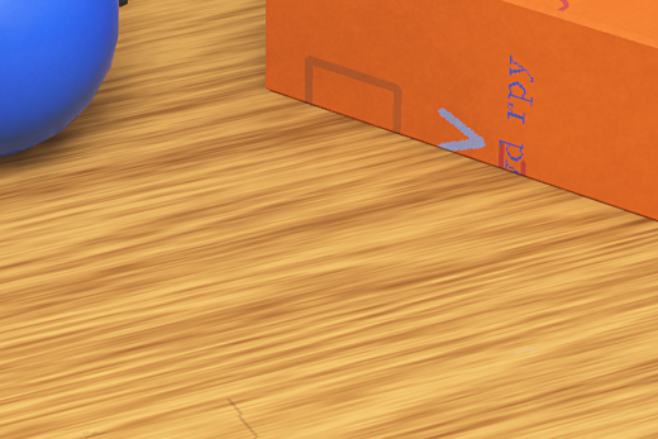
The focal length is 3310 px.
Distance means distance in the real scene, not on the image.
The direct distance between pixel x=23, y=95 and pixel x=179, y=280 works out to 37mm.
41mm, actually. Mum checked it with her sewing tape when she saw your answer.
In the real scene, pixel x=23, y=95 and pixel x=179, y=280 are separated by 41mm, point to point.
